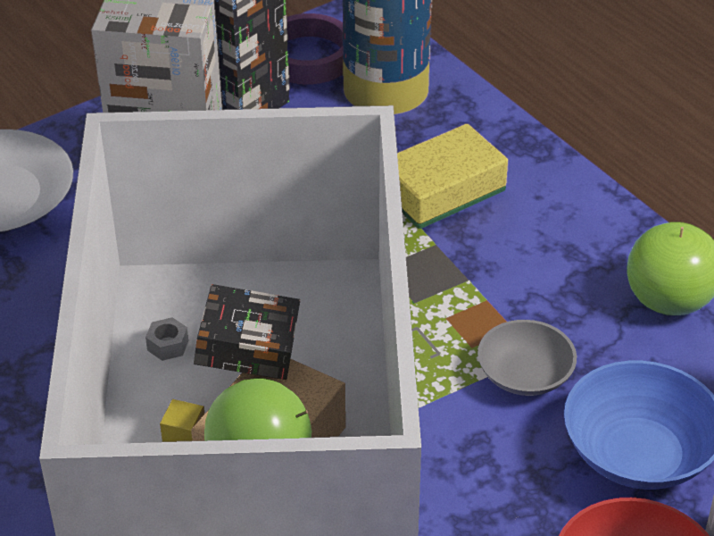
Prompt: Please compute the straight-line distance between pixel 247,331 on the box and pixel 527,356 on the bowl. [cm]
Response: 25.6 centimetres

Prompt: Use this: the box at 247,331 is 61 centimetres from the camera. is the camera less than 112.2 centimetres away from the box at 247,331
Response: Yes

